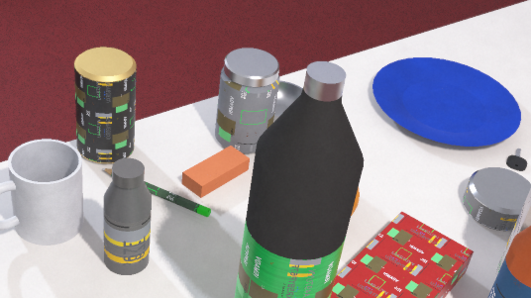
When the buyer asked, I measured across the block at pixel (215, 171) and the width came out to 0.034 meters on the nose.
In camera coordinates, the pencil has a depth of 0.876 meters.
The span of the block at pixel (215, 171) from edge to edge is 0.034 meters.
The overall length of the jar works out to 0.114 meters.
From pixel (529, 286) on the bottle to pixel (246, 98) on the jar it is 0.364 meters.
